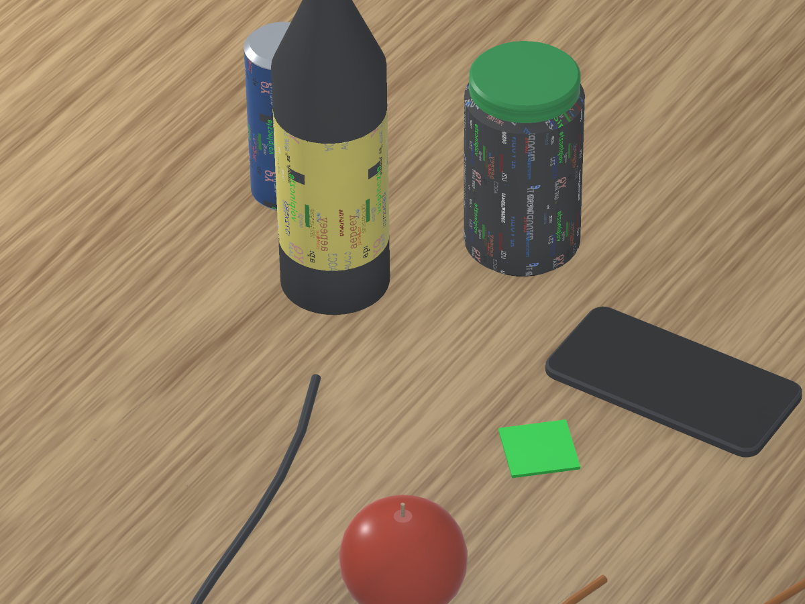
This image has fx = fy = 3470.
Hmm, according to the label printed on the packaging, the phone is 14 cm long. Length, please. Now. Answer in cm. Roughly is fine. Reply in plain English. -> The answer is 14 cm.
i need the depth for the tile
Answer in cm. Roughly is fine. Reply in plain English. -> The depth is 197 cm.
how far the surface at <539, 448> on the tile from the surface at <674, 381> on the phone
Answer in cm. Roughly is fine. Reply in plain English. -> Straight line: 9 cm.
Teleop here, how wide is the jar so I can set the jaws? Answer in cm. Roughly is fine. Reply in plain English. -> 7 cm wide.
